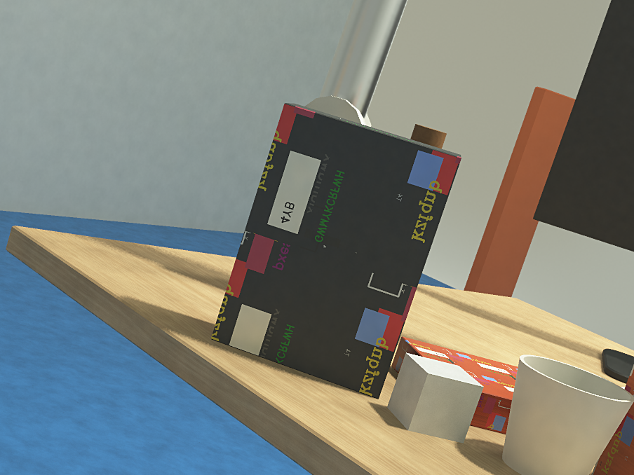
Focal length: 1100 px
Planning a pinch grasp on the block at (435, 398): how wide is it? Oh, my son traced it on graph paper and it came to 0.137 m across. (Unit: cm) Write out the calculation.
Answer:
Real size ≈ 13.7 cm (given)
No estimate is needed, so the answer is 13.7 cm.
